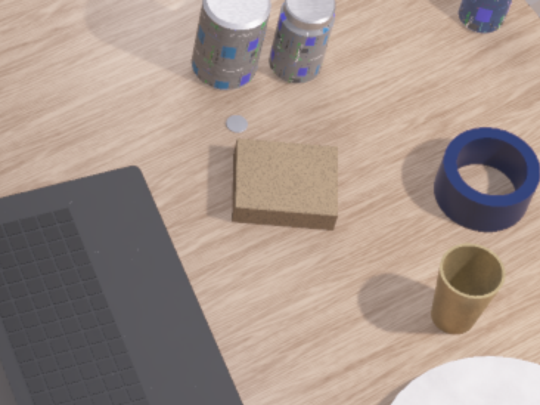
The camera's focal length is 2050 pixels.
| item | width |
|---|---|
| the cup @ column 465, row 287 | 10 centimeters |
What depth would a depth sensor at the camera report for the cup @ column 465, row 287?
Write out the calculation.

True size ≈ 10.0 cm, as given
Opposite edges: (434, 323), (488, 249)
Apparent size = √((488 - 434)² + (323 - 249)²) = 92 px
Depth = focal length · true size / apparent size = 2050 · 10.0 / 92 = 222.8 cm
